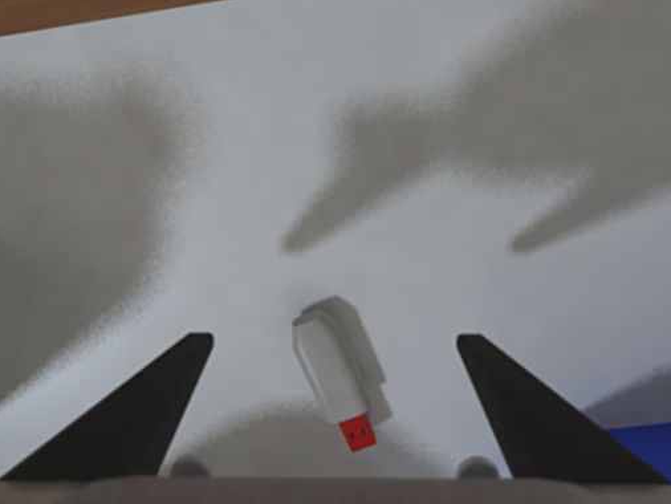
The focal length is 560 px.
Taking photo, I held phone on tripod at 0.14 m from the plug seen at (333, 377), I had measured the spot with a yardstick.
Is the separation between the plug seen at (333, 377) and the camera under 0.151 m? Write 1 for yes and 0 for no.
1
